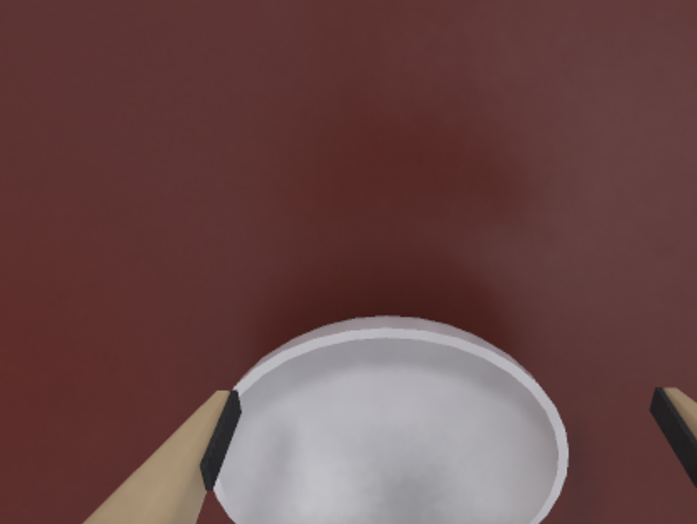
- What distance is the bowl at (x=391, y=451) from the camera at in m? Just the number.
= 0.2
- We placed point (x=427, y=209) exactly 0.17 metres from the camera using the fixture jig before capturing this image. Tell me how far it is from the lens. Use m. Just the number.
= 0.17
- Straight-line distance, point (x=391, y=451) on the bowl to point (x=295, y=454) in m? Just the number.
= 0.04
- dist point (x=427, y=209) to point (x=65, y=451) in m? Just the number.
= 0.18
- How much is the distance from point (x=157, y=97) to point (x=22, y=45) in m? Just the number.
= 0.04
